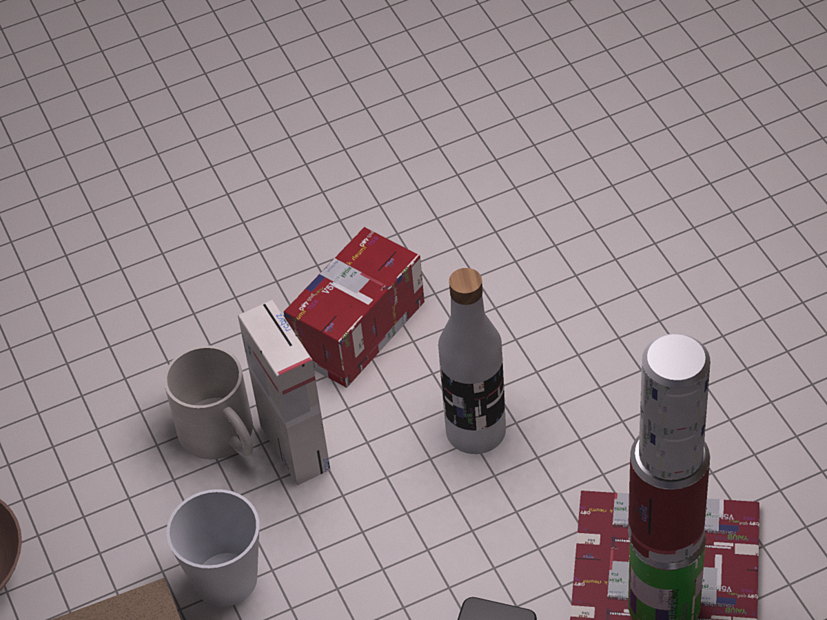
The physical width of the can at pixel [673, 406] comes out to 5 cm.
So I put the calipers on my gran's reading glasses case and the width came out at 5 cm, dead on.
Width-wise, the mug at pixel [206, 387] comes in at 7 cm.
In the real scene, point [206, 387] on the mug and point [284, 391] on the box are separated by 19 cm, point to point.
